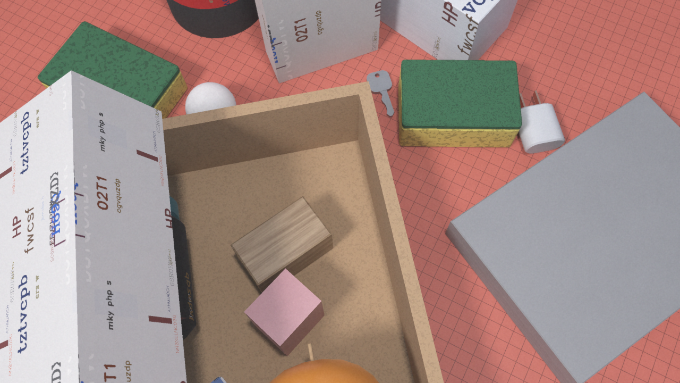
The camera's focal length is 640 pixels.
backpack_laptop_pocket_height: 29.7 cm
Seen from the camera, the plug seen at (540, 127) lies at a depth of 49.4 cm.
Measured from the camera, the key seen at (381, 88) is 52.8 cm away.
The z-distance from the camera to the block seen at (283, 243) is 44.3 cm.
